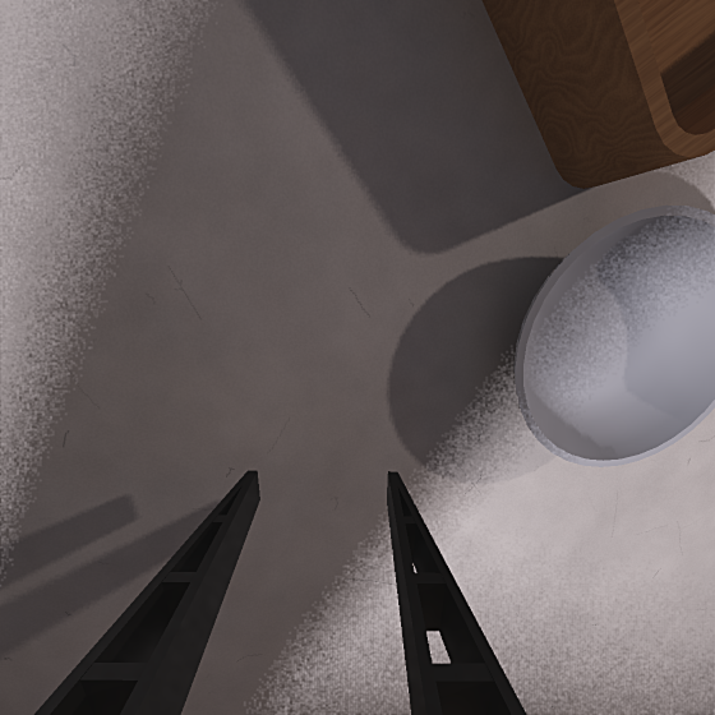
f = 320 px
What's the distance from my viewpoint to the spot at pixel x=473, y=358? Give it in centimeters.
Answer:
13.1
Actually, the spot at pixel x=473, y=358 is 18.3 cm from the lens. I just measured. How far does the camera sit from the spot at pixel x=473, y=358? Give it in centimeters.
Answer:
18.3
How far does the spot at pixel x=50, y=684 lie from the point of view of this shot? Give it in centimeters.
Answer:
20.6
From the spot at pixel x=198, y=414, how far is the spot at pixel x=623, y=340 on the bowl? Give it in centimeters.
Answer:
24.8
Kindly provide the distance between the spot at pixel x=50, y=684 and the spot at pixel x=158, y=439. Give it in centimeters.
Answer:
19.6
